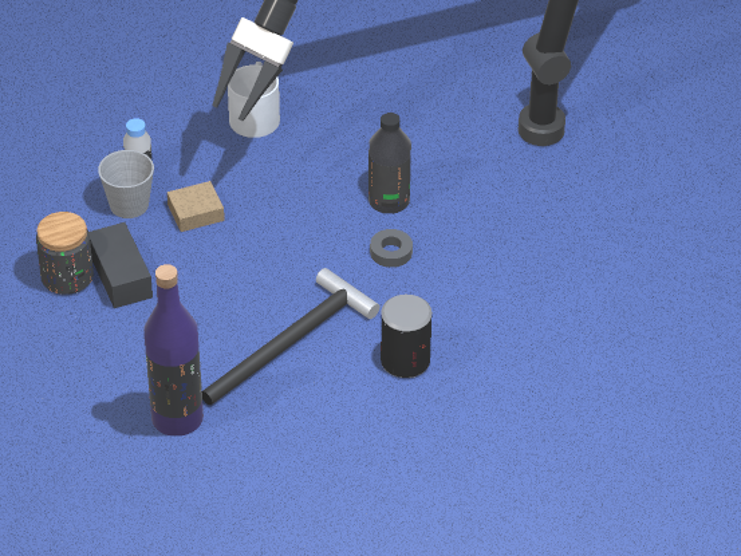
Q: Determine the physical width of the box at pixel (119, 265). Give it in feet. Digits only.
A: 0.2
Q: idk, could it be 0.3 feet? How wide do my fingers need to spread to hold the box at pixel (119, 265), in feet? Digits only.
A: 0.2
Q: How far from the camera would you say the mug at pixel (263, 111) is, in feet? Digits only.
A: 13.2
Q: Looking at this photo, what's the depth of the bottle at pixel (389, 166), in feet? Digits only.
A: 12.7
